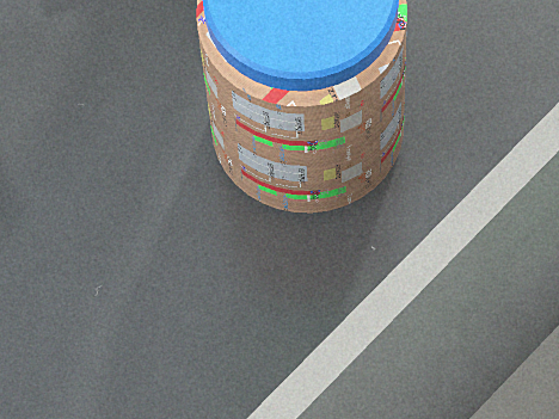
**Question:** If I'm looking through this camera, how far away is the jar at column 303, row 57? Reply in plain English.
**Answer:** Approximately 1038 millimetres.

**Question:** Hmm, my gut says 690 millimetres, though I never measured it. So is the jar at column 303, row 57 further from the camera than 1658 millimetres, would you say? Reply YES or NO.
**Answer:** NO.

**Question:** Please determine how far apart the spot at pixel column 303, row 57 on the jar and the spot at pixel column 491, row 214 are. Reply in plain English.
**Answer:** I'd say 152 millimetres.

